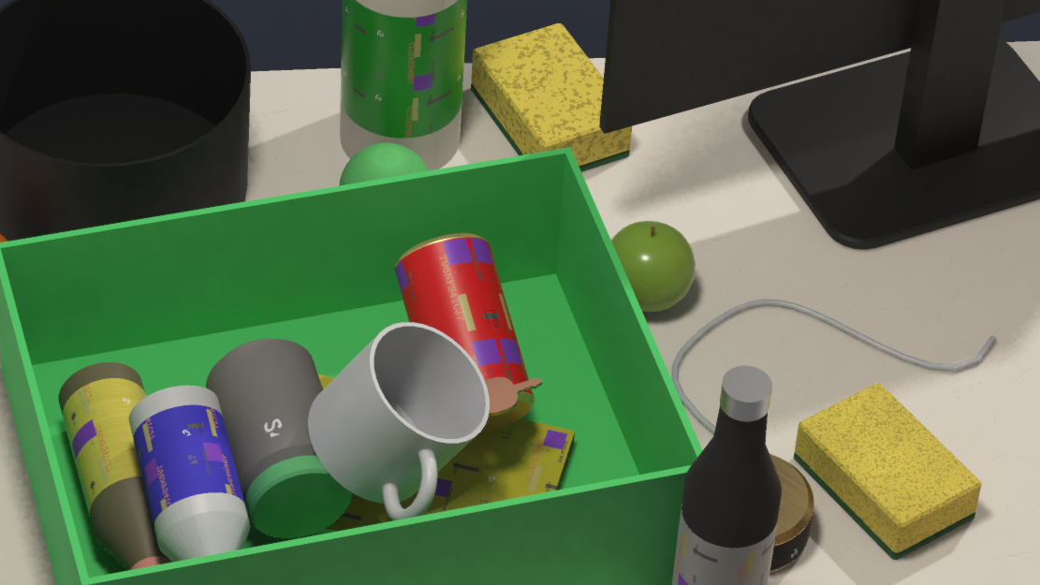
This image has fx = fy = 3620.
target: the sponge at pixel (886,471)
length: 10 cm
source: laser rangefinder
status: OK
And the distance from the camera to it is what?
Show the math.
True size: about 10.0 cm (your figure)
Edges: (827, 409), (947, 531)
Size in the image = sqrt((947 - 827)^2 + (531 - 409)^2) = 171 px
Depth = focal length * true size / size in the image = 3620 * 10.0 / 171 = 211.7 cm
